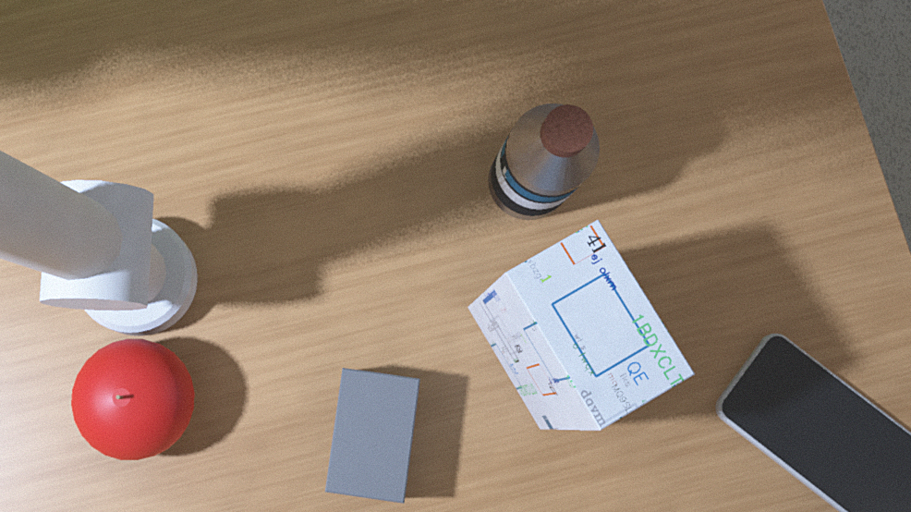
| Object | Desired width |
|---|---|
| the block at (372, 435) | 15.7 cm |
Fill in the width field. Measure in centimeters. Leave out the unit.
5.2

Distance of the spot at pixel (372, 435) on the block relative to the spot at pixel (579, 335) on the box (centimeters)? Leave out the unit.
17.1

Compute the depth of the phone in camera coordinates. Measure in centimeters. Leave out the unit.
69.6

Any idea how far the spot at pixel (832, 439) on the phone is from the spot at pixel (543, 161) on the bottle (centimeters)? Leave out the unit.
29.6

